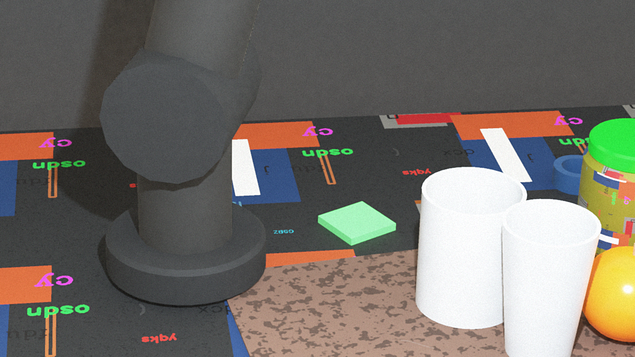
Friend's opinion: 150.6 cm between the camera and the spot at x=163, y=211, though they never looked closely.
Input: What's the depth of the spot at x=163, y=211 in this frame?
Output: The range from the camera to the spot at x=163, y=211 is 125.8 cm.
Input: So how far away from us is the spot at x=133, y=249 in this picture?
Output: Relative to the camera, the spot at x=133, y=249 sits at a depth of 127.9 cm.
